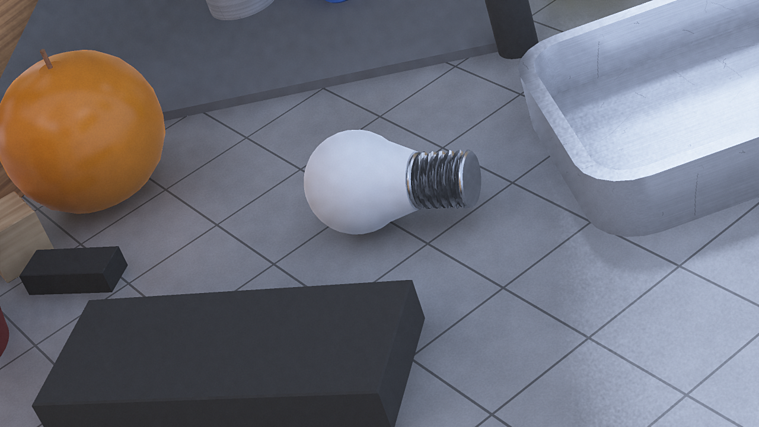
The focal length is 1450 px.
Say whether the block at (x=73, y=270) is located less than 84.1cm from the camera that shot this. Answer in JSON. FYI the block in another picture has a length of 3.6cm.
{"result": true}
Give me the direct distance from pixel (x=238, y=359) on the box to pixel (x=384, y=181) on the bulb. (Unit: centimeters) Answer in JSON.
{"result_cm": 10.6}
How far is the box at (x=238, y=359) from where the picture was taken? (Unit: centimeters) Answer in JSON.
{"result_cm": 57.6}
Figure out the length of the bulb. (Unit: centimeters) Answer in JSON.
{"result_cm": 7.7}
